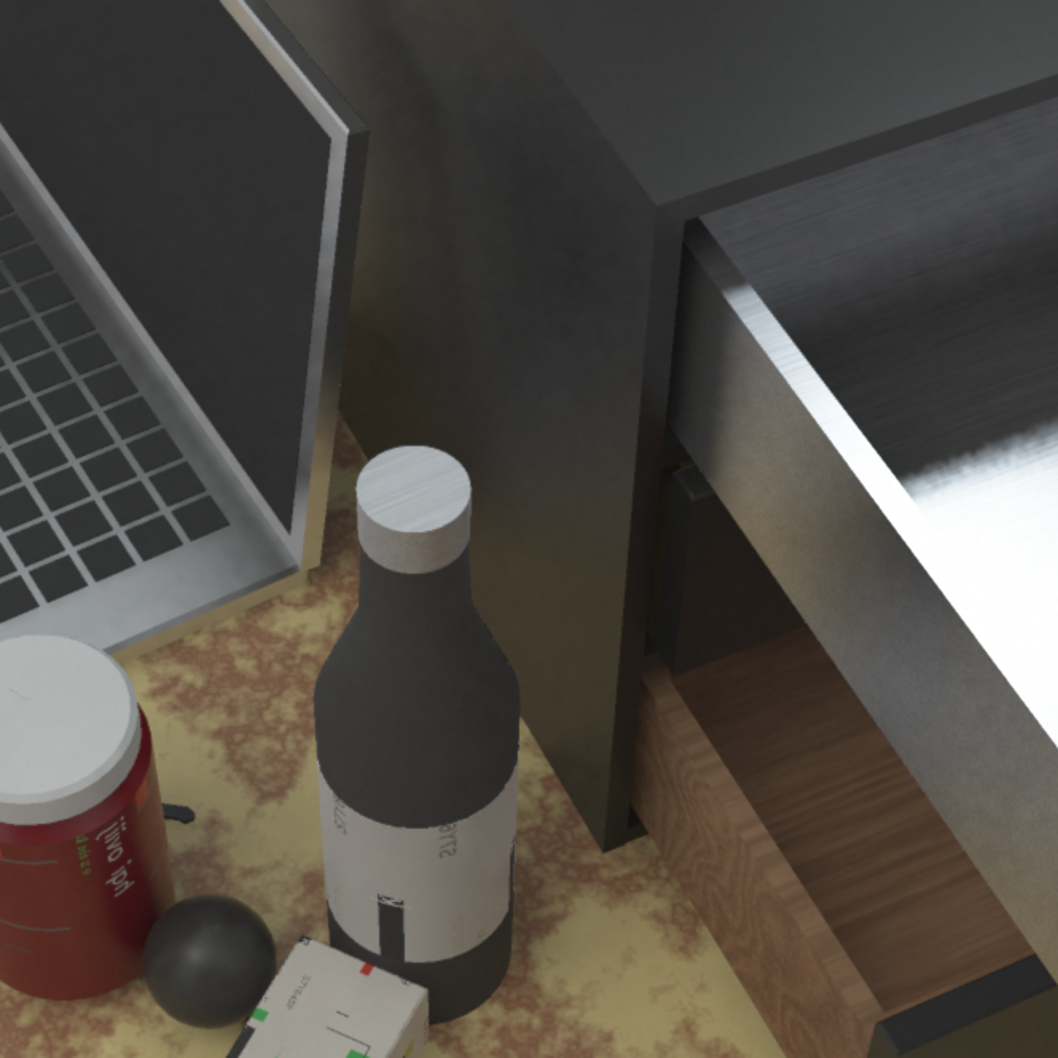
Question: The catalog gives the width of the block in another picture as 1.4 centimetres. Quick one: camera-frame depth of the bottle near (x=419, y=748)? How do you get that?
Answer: True span: about 5.8 cm
Edge pixels: (316, 735), (518, 735)
Span in pixels = 518 - 316 = 202 px
Focal length: about 2680 px
Distance from the camera = focal length * true span / span in pixels = 2680 * 5.8 / 202 = 77.0 cm
